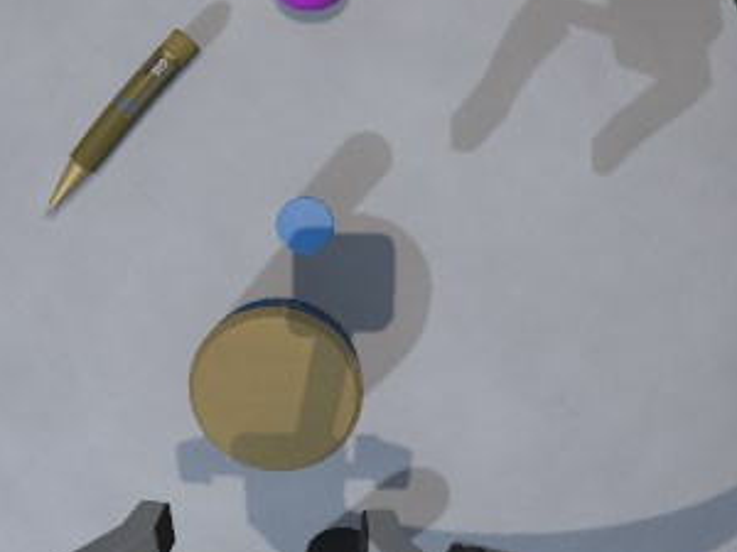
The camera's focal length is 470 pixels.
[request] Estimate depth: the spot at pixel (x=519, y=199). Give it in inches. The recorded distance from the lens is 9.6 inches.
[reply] 9.6 inches.
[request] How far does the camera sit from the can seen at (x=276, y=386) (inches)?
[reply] 8.2 inches.
